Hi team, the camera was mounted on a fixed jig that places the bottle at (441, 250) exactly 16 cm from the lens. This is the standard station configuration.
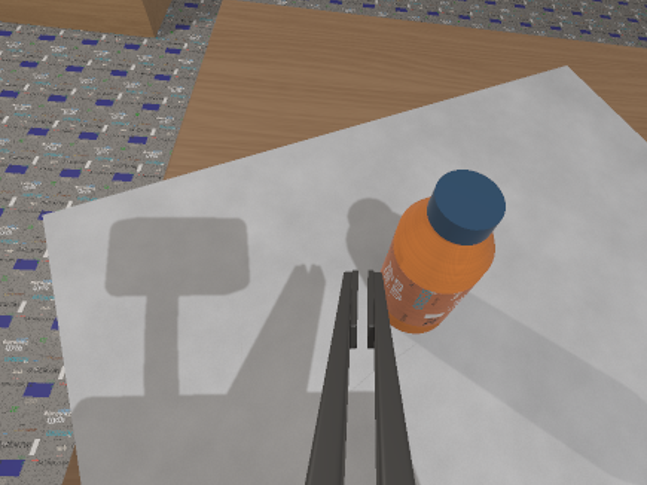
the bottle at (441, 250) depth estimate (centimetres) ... 16
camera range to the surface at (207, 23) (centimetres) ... 157.4
